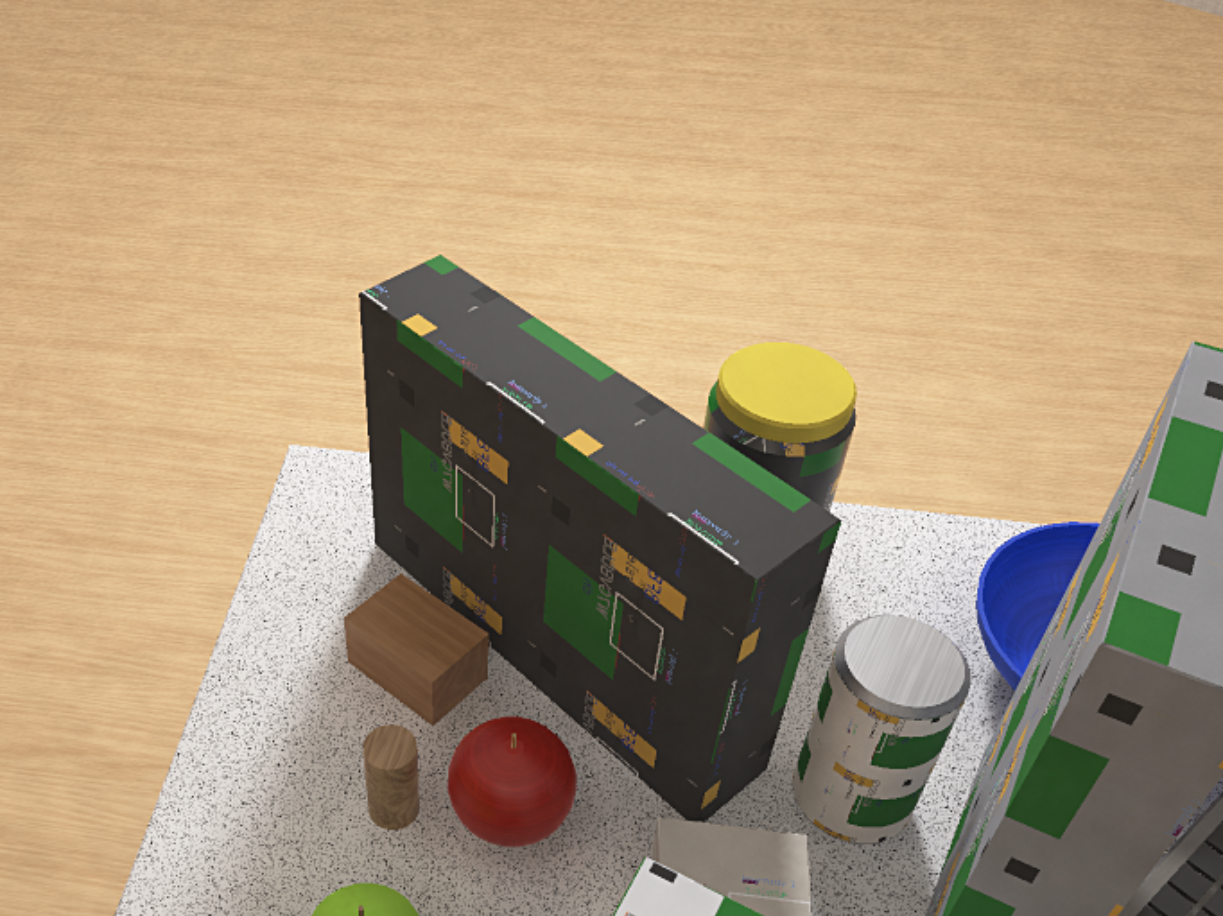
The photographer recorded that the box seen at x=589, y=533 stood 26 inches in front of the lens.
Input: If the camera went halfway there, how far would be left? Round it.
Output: 13 inches
